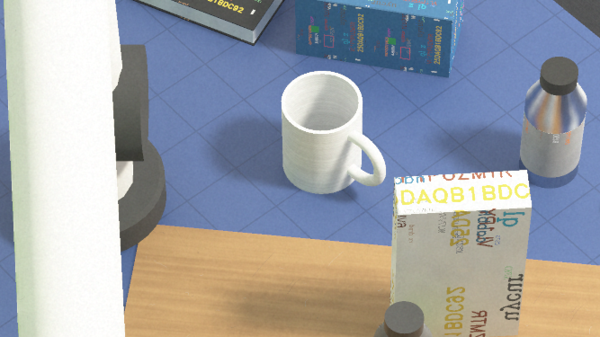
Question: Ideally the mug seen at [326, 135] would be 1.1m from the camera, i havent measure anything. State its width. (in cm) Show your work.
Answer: Depth ≈ 207.9 cm
Edge pixels: (282, 138), (362, 125)
Size in the image = √((362 - 282)² + (138 - 125)²) = 81 px
Focal length ≈ 2540 px
True size = depth × size in the image / focal length = 207.9 × 81 / 2540 = 6.6 cm
